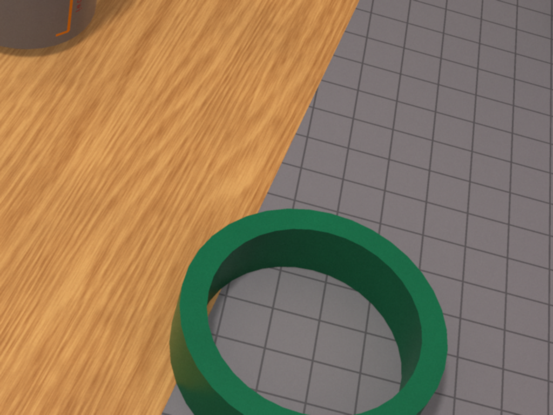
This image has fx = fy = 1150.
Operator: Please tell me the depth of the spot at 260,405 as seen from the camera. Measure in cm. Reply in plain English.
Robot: Estimated at 36.9 cm.
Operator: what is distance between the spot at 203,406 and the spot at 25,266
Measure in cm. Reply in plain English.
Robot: Close to 8.5 cm.
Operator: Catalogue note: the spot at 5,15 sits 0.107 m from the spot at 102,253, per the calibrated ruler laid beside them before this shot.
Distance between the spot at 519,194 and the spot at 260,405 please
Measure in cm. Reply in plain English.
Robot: It comes to 17.4 cm.
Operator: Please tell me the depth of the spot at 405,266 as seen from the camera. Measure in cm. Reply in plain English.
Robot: 41.8 cm.
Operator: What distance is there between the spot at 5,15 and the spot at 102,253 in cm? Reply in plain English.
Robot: 10.7 cm
